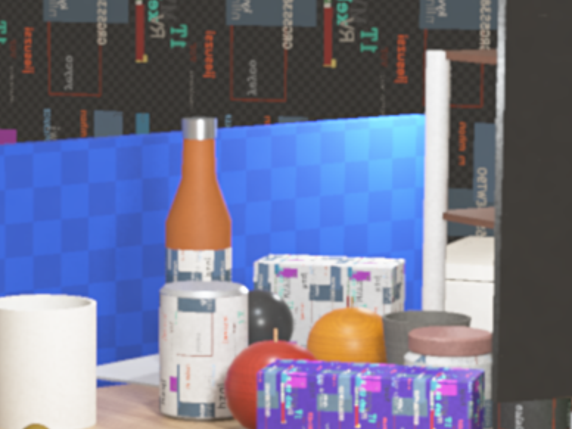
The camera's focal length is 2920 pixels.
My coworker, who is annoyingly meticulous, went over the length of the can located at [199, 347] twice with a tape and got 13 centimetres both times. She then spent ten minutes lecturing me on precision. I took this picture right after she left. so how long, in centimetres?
No need to estimate: it's 13 centimetres.
